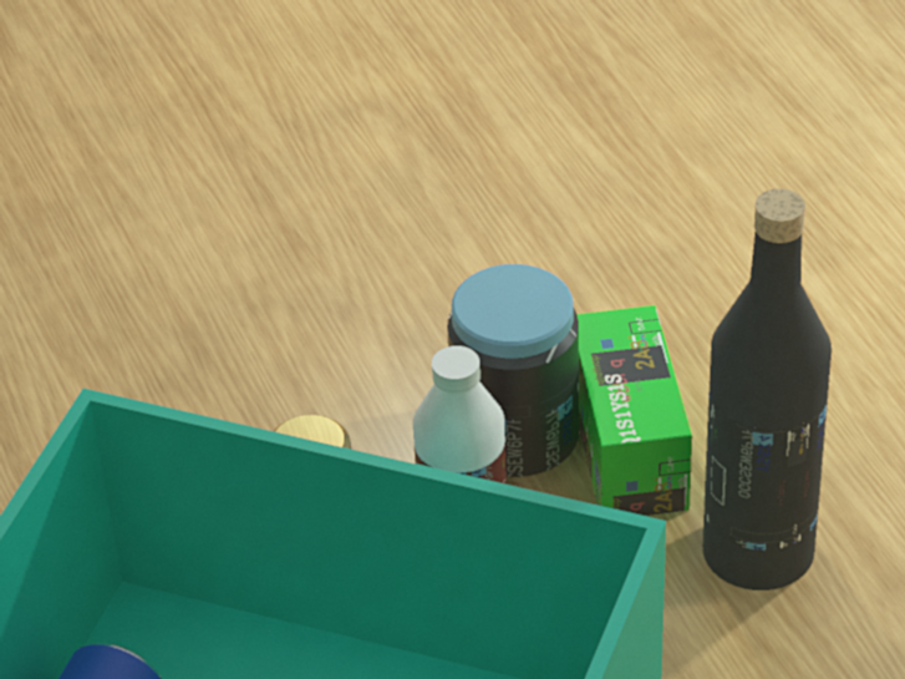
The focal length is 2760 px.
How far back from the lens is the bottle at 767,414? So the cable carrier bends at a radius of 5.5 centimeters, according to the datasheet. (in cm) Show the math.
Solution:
Actual span ≈ 7.6 cm
Endpoints: (708, 385), (829, 393)
Span in the image = √((829 − 708)² + (393 − 385)²) = 121 px
Depth = focal length × actual span / span in the image = 2760 × 7.6 / 121 = 173.4 cm
